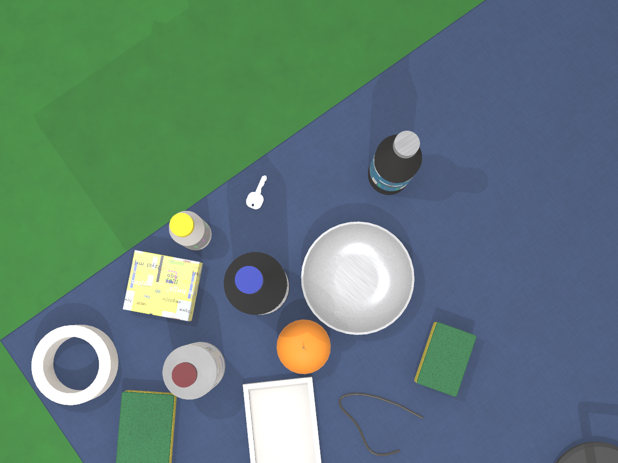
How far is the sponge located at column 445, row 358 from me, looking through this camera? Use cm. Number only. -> 119.2
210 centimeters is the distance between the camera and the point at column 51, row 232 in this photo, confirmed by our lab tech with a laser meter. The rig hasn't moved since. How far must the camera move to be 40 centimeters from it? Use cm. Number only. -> 170
